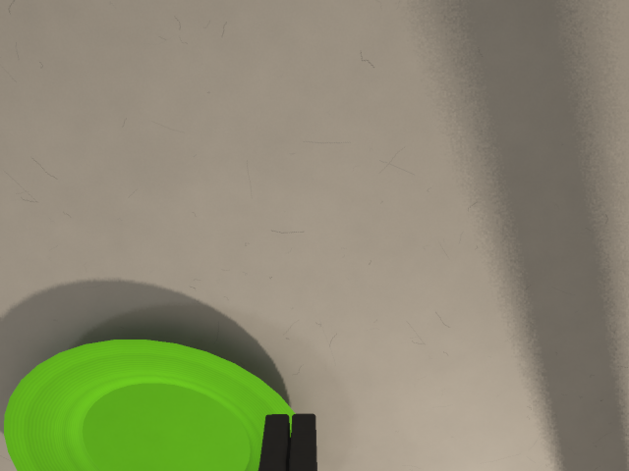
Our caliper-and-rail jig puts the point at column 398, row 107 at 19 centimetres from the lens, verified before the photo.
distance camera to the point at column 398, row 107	19 centimetres
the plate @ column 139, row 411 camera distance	27 centimetres
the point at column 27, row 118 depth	19 centimetres
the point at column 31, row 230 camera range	22 centimetres
